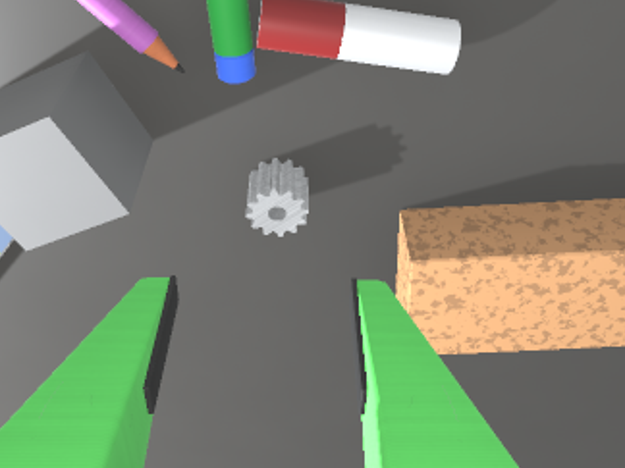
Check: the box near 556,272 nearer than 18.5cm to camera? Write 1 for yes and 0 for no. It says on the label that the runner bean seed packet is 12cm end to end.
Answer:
0
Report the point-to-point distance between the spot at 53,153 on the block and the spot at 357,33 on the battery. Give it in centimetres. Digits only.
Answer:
10.2
